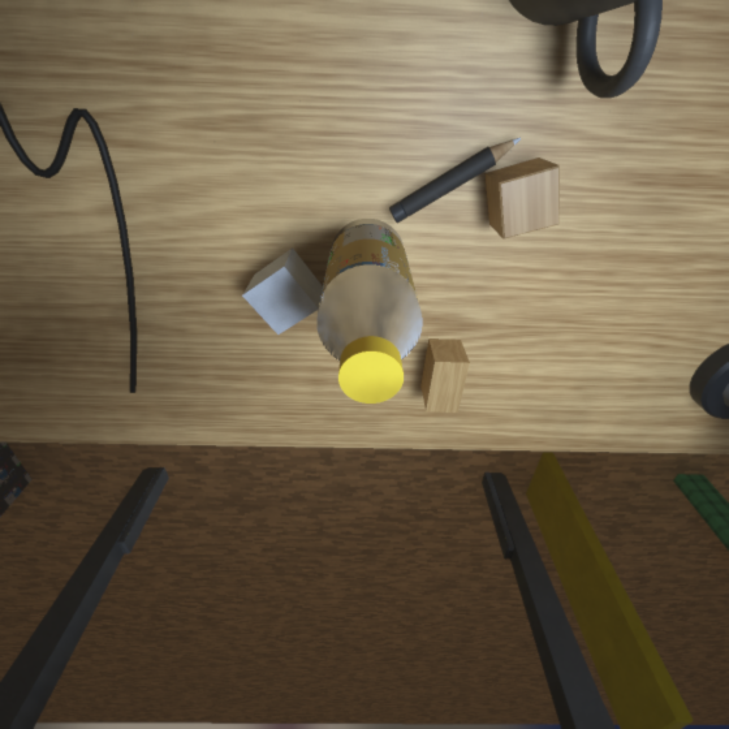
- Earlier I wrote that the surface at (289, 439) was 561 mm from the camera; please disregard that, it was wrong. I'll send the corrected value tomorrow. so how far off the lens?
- Approximately 429 mm
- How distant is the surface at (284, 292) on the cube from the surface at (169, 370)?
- Approximately 166 mm
